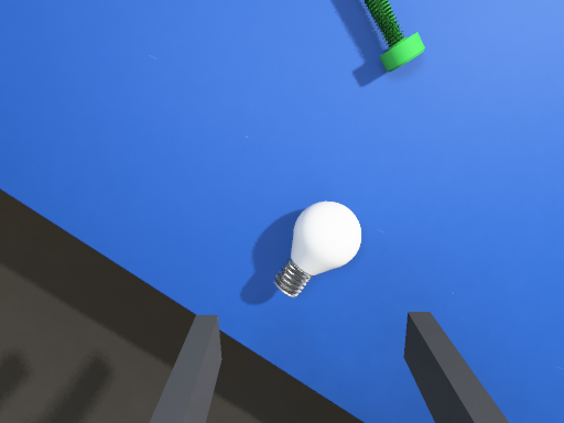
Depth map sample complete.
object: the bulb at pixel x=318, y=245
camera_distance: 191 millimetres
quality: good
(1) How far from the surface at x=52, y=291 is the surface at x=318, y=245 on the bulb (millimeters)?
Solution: 339
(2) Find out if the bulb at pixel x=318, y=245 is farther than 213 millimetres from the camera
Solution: no
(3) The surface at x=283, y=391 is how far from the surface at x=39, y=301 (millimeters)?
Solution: 330
